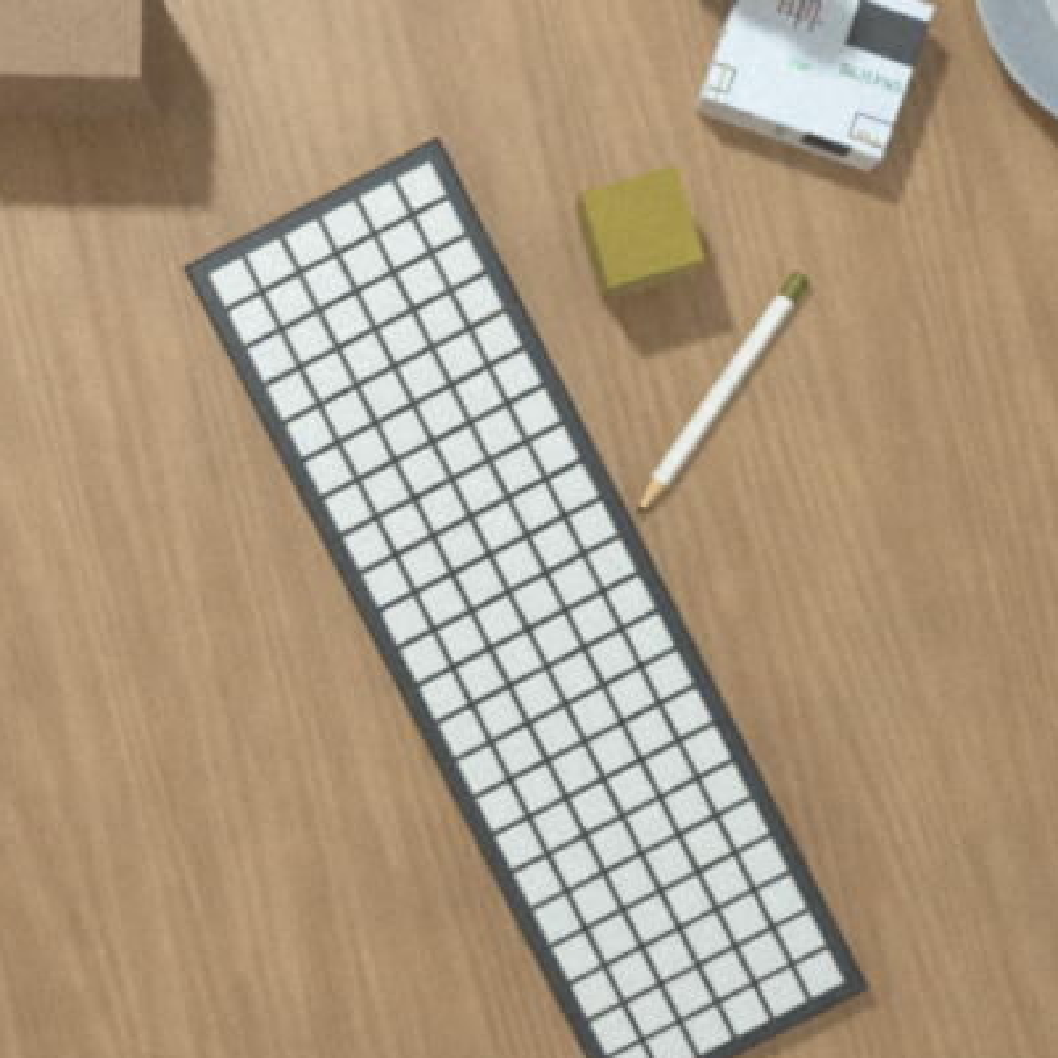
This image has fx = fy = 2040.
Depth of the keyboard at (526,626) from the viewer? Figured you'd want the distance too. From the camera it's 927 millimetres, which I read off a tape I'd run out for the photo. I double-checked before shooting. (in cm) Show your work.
Distance = 92.7 cm (from the question)
Answer: 92.7 cm
